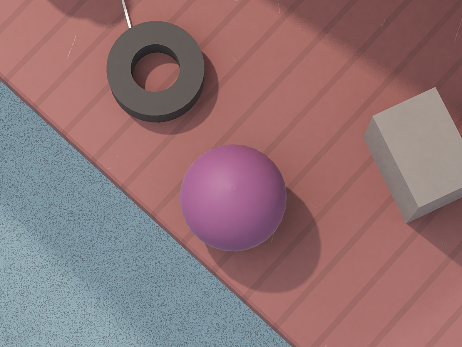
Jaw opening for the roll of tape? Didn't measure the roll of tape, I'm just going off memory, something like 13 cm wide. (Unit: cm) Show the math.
Distance ≈ 86.0 cm
Endpoints: (110, 87), (202, 56)
Size in the image = sqrt((202 - 110)^2 + (87 - 56)^2) = 97 px
Focal length ≈ 1330 px
Physical size = distance * size in the image / focal length = 86.0 * 97 / 1330 = 6.3 cm
